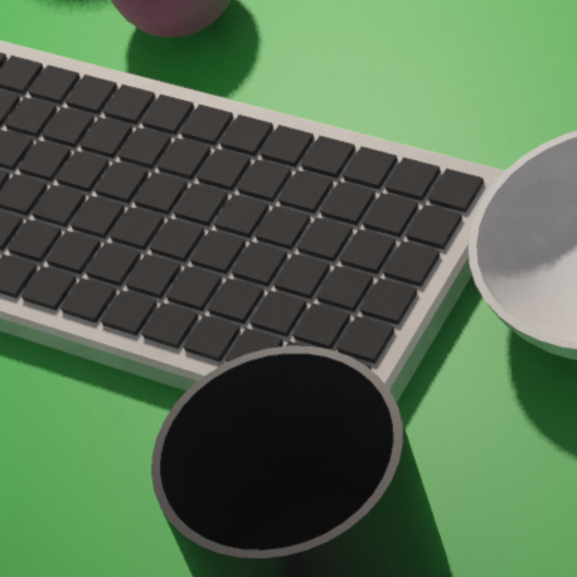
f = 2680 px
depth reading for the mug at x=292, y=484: 96.3 cm.
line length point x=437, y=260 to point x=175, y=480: 16.3 cm.
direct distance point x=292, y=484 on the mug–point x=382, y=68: 21.7 cm.
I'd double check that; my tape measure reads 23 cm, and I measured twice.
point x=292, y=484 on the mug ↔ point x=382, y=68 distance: 23 cm.
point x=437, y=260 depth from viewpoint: 107.6 cm.
